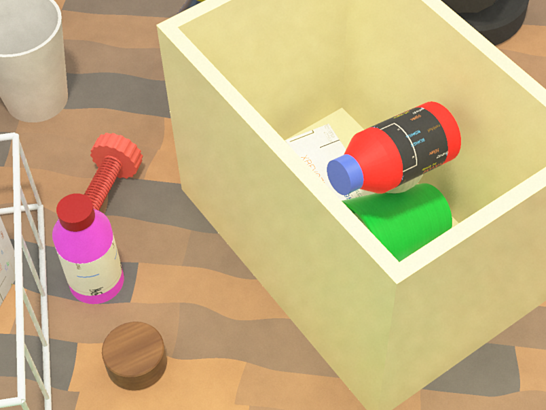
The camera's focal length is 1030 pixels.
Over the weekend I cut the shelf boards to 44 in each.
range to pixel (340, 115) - 41.3 in
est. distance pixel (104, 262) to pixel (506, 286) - 13.3 in
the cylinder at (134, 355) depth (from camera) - 34.1 in
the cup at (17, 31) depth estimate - 41.1 in
